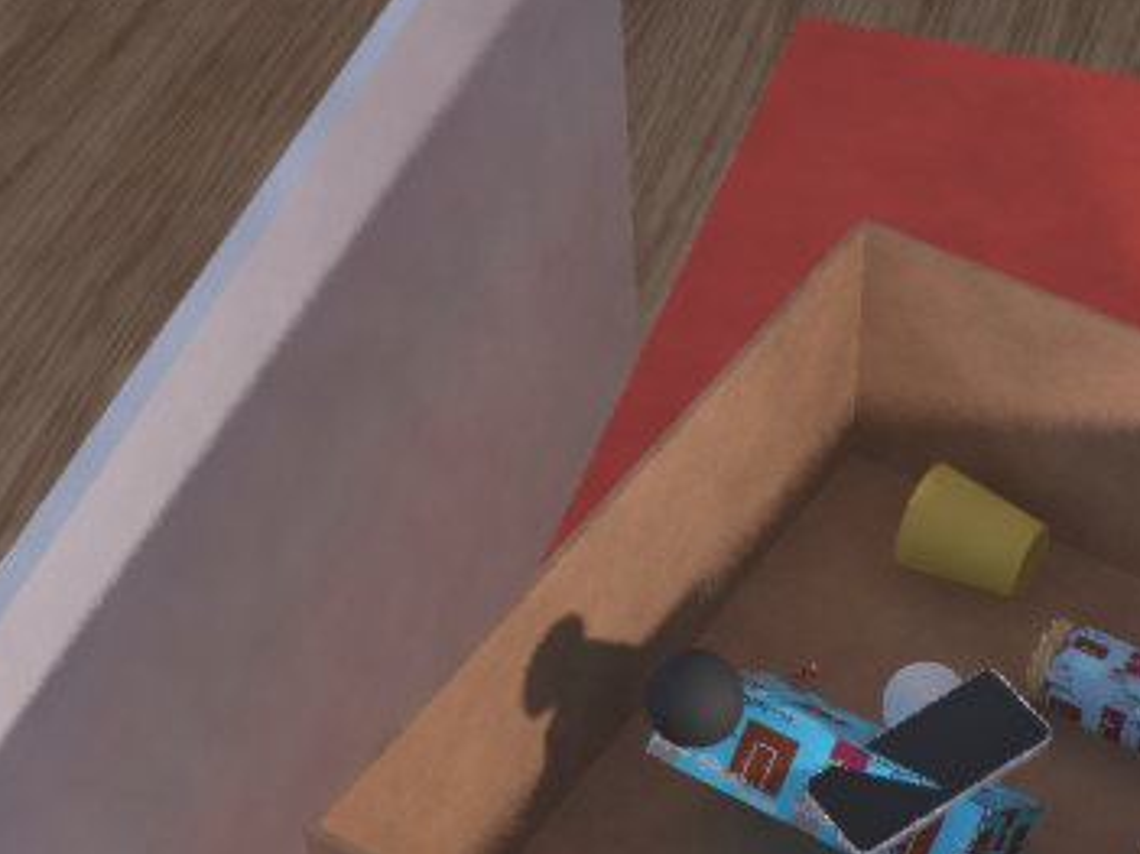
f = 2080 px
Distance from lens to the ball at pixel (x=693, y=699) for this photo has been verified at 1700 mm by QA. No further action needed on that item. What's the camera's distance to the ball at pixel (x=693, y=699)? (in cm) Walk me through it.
Distance = 170.0 cm (from the question)
There's nothing to calculate: the depth is 170.0 cm.
